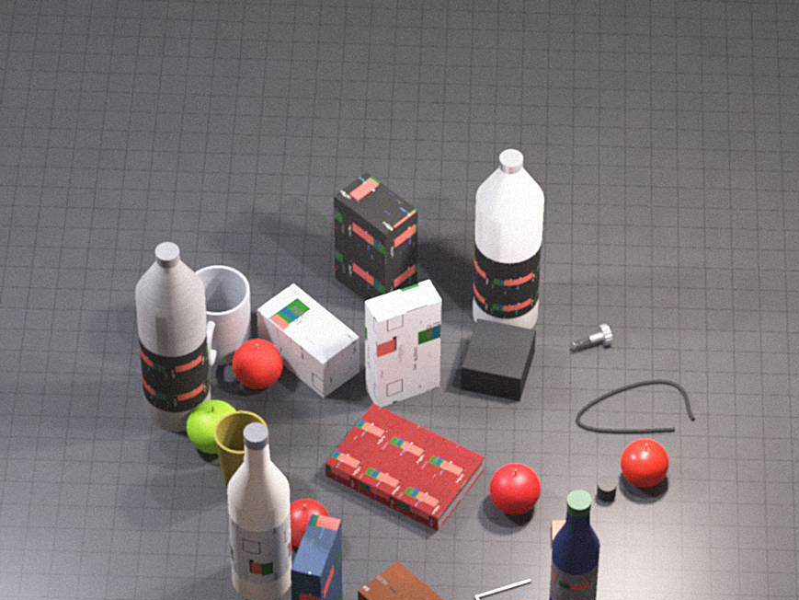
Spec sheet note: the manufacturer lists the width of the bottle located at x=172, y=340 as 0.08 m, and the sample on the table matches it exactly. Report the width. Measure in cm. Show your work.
Actual size ≈ 8.0 cm (given)
So the width is 8.0 cm.
